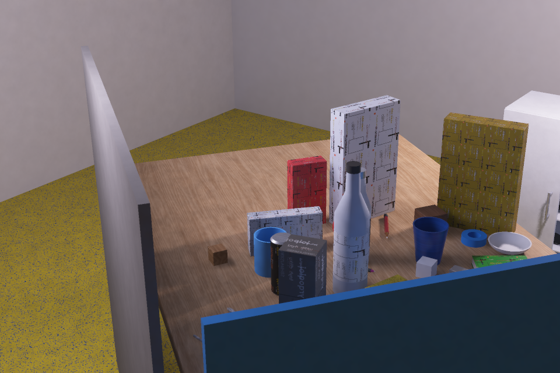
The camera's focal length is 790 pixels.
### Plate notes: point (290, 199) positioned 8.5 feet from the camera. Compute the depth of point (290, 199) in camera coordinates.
8.5 feet from the camera.

